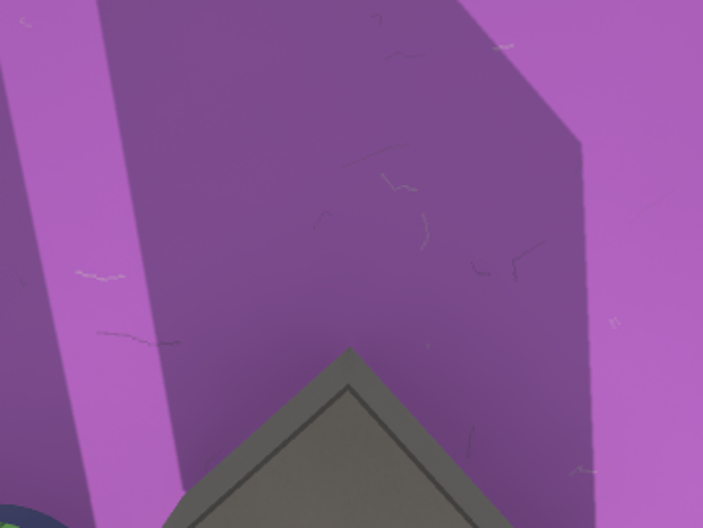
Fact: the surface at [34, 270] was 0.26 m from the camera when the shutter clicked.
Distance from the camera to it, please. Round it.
0.26 m
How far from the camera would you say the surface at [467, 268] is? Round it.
0.26 m
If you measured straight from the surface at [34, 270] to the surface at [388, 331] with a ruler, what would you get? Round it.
0.08 m
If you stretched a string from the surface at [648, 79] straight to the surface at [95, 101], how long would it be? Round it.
0.12 m
